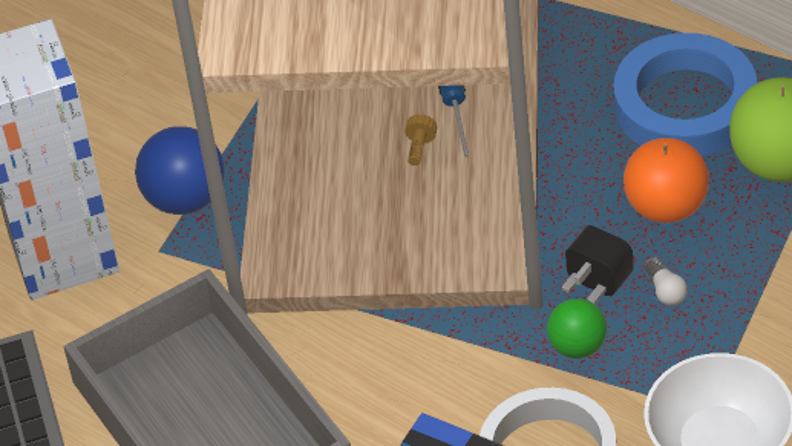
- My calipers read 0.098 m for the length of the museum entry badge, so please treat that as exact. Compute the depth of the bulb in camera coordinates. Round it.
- 2.1 m
